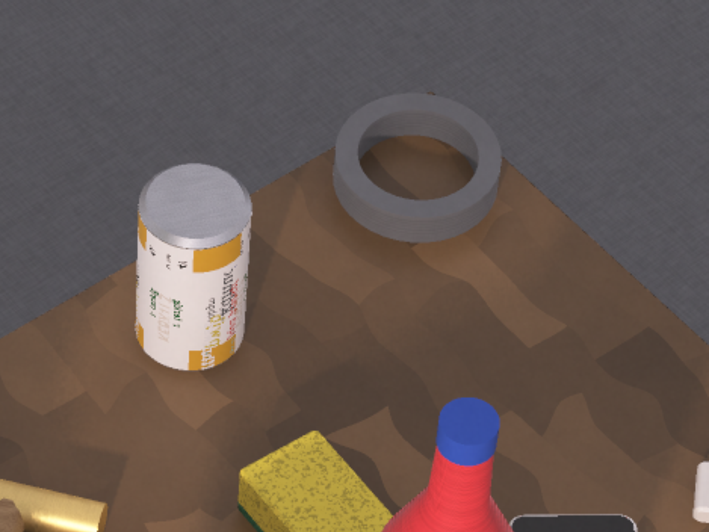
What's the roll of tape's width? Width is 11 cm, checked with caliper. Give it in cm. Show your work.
True span ≈ 11.0 cm, as given
So the width is 11.0 cm.
